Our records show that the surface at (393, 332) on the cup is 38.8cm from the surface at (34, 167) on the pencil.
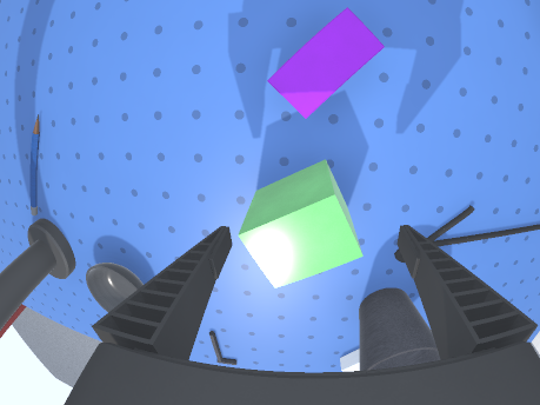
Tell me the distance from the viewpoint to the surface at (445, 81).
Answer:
The camera is 15.5cm from the surface at (445, 81).
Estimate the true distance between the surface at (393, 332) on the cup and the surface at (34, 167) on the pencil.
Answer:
38.8cm
